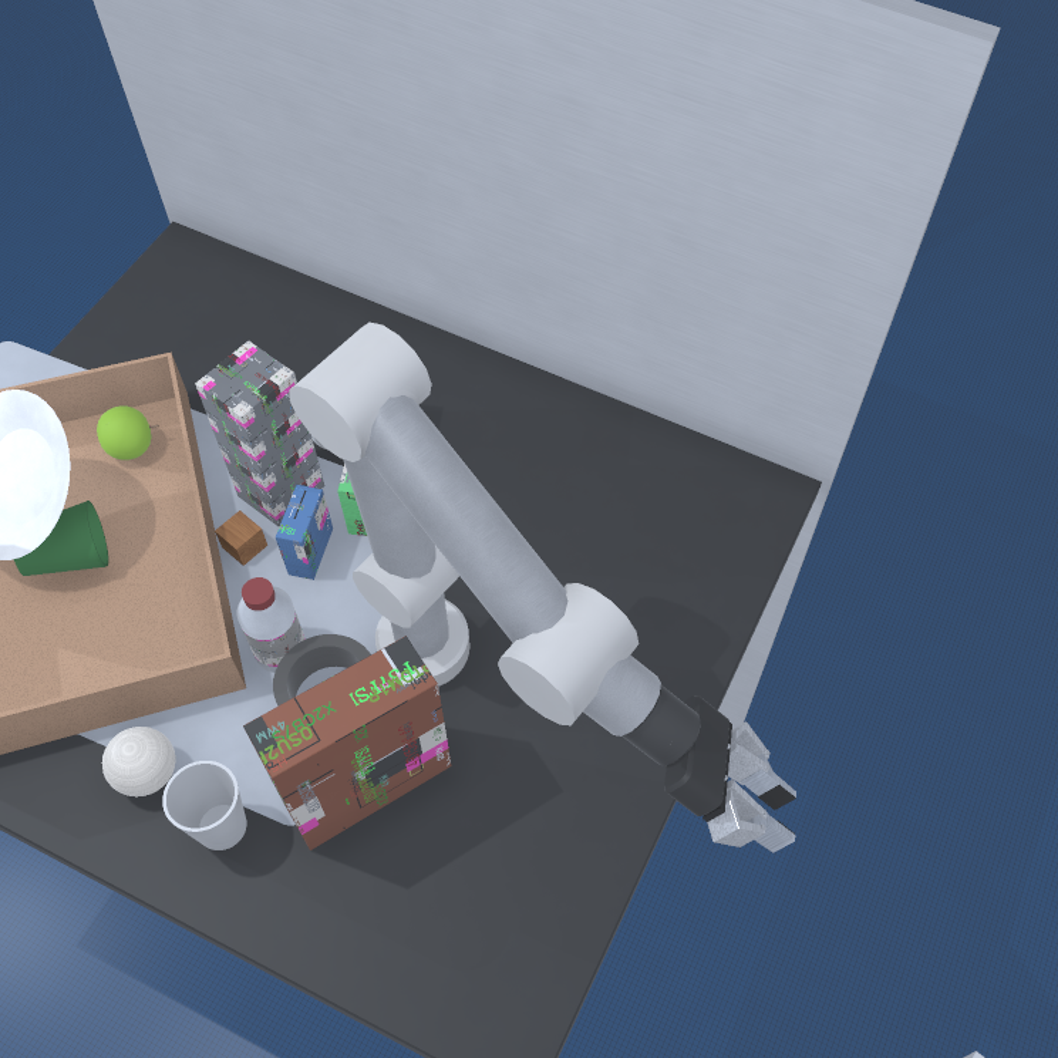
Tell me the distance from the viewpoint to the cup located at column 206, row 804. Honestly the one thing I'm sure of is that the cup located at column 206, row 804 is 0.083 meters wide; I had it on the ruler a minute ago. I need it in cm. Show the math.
Real span = 8.3 cm (given)
Edges: (172, 776), (245, 827)
Span in the image = √((245 − 172)² + (827 − 776)²) = 89 px
Focal length ≈ 1220 px
Distance = focal length × real span / span in the image = 1220 × 8.3 / 89 = 113.8 cm
